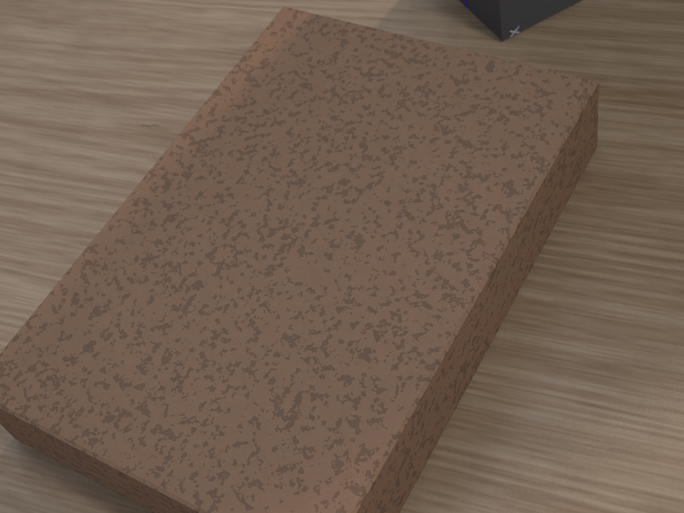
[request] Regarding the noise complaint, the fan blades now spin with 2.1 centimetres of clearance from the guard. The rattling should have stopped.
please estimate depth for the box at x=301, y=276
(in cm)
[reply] around 24.9 centimetres
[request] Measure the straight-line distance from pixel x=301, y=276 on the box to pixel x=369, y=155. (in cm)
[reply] around 4.2 centimetres
